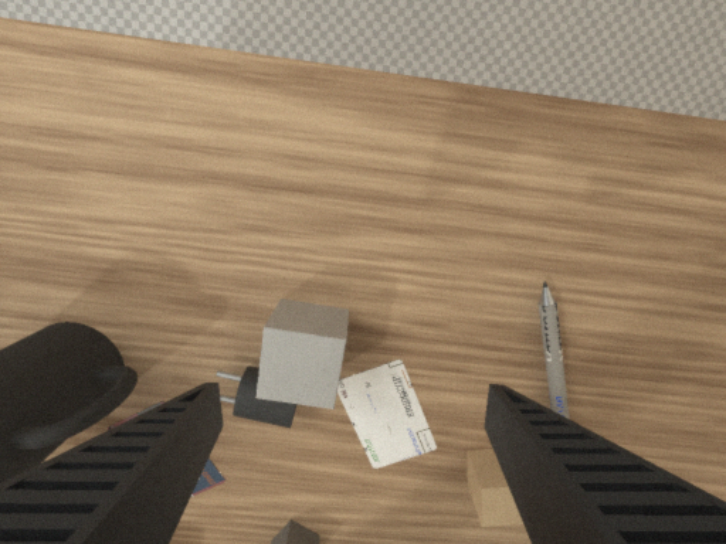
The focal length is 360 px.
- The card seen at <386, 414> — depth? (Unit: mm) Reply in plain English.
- 272 millimeters, roughly.
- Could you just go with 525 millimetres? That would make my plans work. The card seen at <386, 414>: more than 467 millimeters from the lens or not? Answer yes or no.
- No.
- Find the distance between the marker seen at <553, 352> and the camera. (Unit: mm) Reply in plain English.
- 247 millimeters or so.
